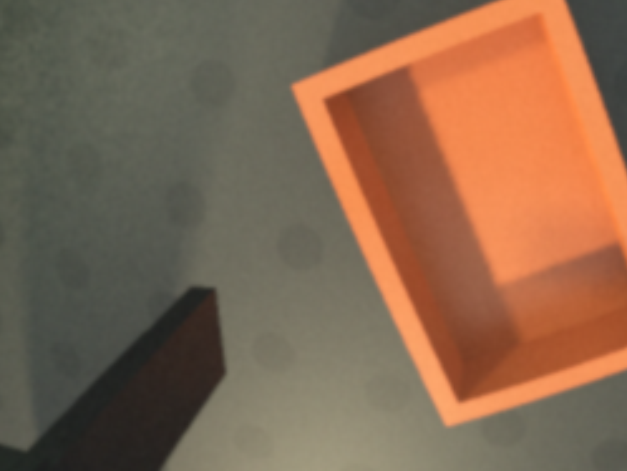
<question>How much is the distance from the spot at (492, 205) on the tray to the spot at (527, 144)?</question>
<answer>24 mm</answer>
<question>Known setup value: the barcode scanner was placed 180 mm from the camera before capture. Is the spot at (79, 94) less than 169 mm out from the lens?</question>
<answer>no</answer>
